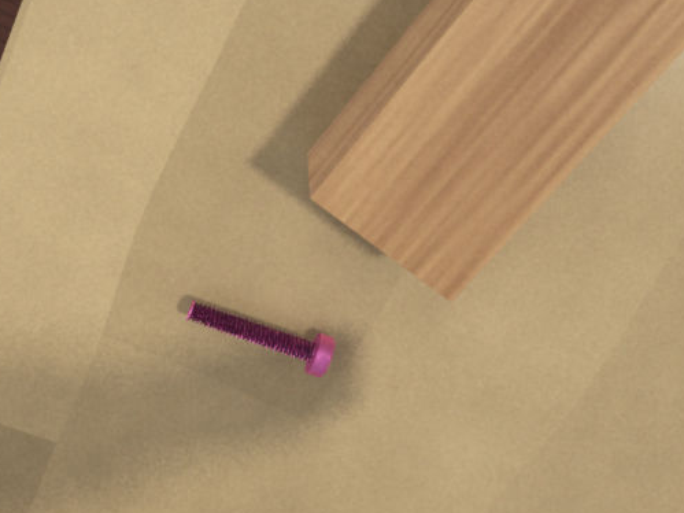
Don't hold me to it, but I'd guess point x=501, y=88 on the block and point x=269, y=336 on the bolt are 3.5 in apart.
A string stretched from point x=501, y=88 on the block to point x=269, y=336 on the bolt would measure 3 in.
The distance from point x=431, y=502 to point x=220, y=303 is 3 in.
